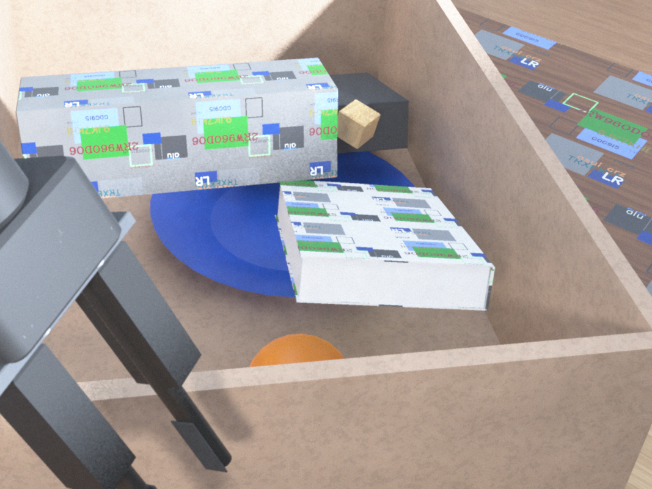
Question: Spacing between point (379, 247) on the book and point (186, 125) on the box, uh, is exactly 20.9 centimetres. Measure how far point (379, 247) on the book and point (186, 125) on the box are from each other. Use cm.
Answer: 20.9 centimetres

